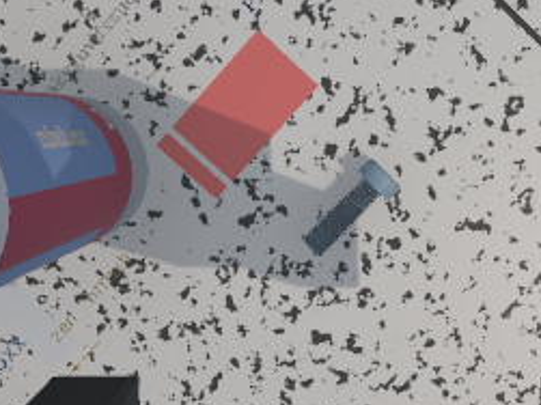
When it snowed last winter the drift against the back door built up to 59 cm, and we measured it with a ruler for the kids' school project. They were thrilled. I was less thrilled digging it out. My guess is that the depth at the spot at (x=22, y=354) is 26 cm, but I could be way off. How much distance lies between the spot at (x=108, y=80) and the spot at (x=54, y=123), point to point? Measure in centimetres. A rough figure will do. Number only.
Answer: 5
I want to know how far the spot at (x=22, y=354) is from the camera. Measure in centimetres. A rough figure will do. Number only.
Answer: 21
